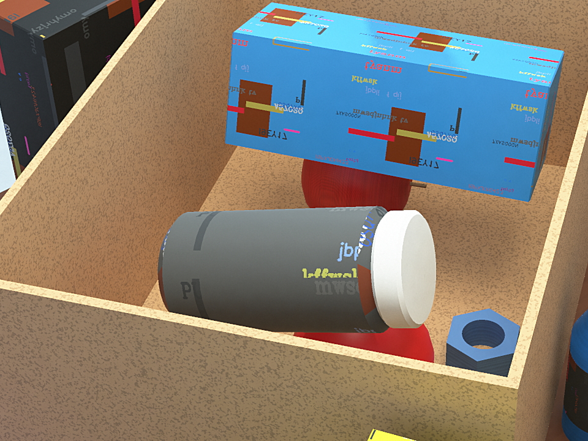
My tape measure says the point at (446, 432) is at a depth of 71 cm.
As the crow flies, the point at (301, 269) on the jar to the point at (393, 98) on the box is 19 cm.
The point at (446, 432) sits 71 cm from the camera.
